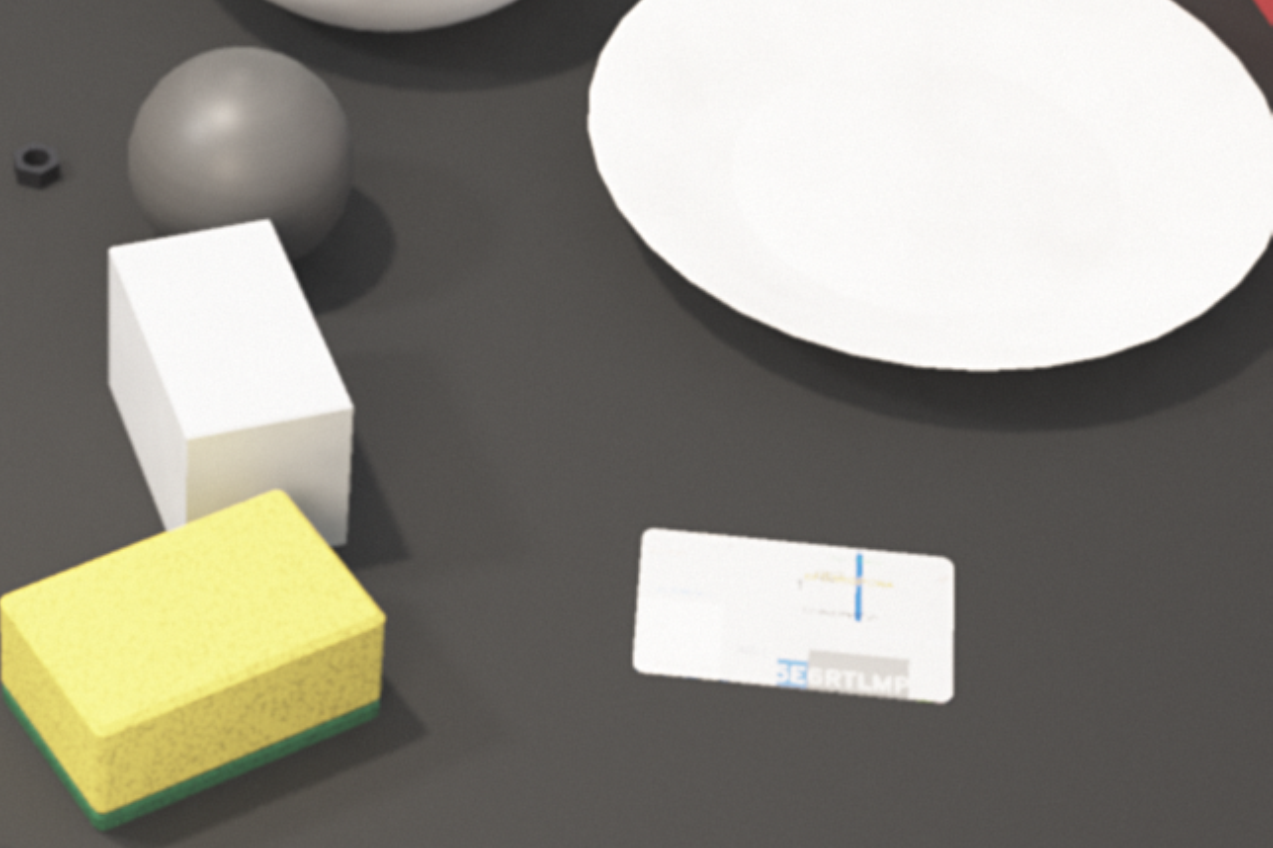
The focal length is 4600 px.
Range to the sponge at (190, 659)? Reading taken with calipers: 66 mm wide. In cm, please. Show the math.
Actual size: about 6.6 cm (your figure)
Opposite edges: (145, 542), (241, 772)
Size in the image = sqrt((241 - 145)^2 + (772 - 542)^2) = 249 px
Depth = focal length * actual size / size in the image = 4600 * 6.6 / 249 = 121.9 cm
